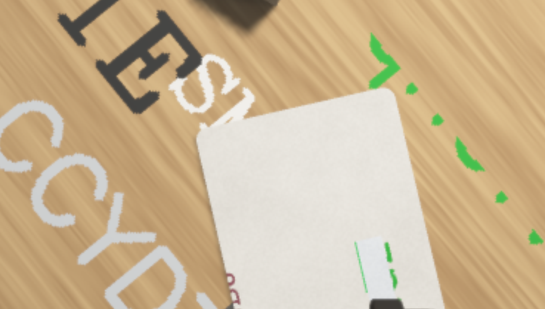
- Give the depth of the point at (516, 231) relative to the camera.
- 275 mm
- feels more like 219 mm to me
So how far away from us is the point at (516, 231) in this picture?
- 275 mm
